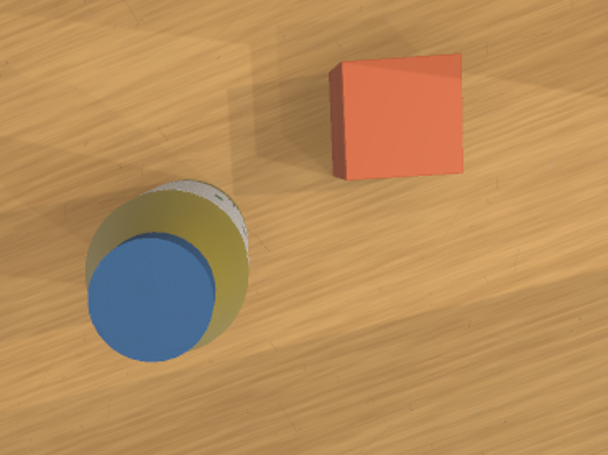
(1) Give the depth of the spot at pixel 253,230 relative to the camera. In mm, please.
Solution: Roughly 305 millimetres
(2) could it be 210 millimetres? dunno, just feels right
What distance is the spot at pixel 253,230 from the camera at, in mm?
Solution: Roughly 305 millimetres
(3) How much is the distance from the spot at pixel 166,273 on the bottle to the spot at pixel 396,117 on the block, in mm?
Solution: Roughly 117 millimetres
